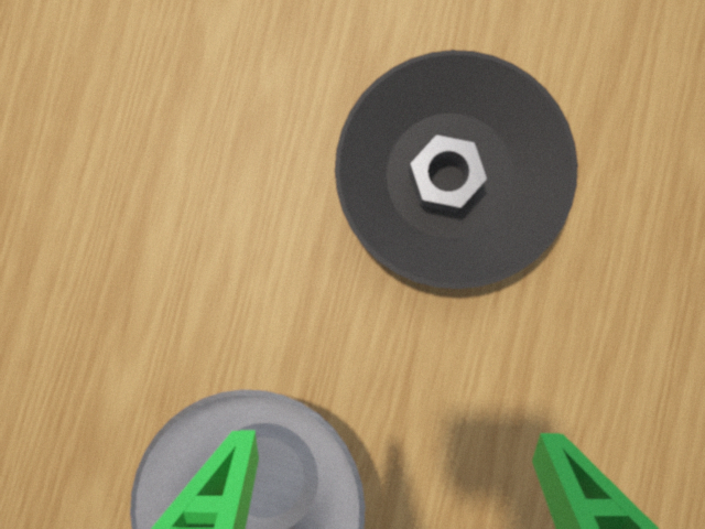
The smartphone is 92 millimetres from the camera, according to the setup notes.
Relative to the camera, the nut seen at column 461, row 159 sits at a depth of 286 millimetres.
